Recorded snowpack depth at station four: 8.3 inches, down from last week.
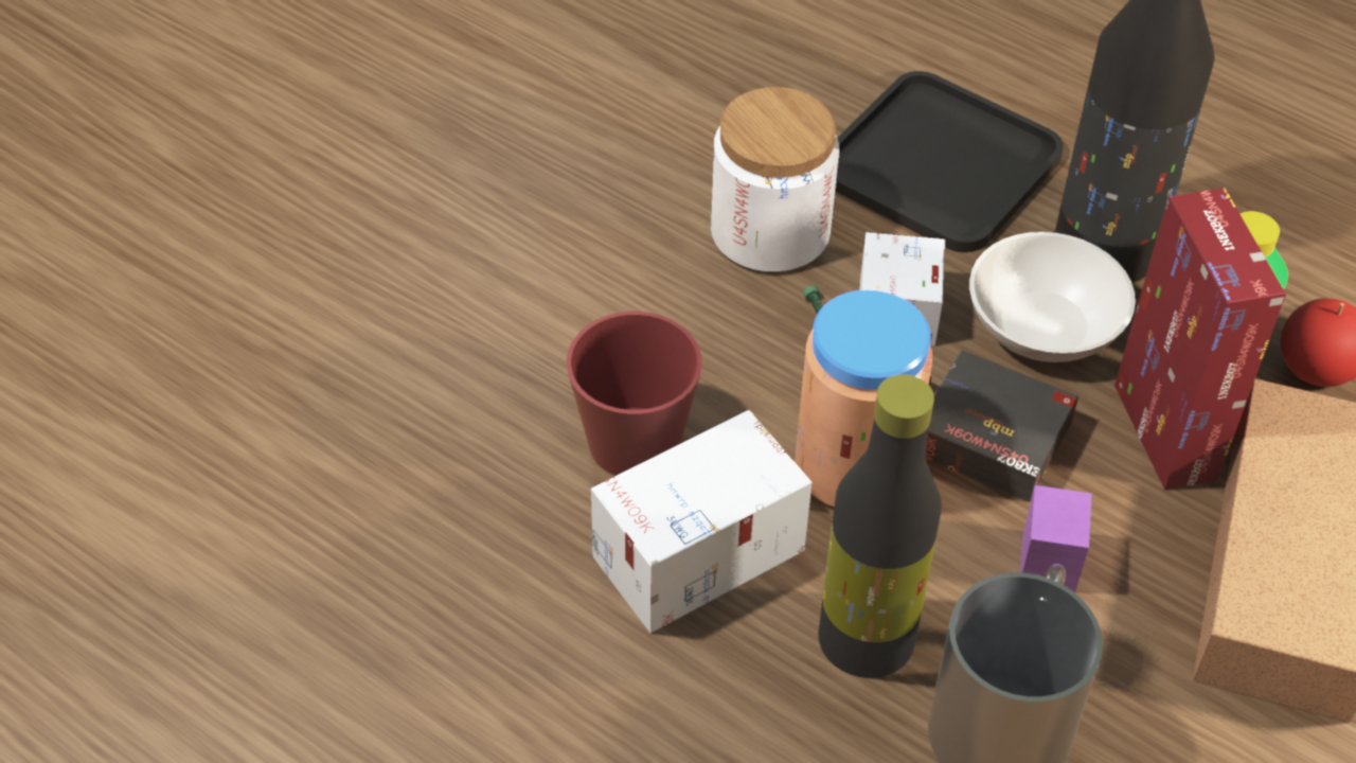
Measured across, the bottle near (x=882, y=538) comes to 2.3 inches.
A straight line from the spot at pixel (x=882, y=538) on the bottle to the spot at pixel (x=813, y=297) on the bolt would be 13.1 inches long.
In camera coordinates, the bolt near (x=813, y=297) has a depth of 54.6 inches.
